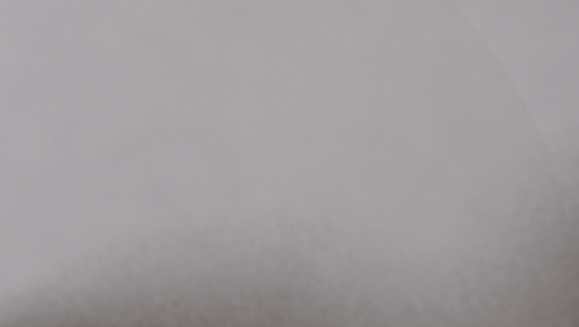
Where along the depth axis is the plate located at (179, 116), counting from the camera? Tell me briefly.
Somewhere near 13.5 cm.
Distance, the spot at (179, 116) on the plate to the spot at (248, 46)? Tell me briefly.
My estimate is 1.5 cm.
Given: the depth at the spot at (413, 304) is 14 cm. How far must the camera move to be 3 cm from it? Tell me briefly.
Going by the figure you gave, it's 11 cm.
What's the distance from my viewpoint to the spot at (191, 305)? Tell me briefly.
13.7 cm.
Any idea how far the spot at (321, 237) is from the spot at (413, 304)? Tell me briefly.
Straight line: 1.7 cm.
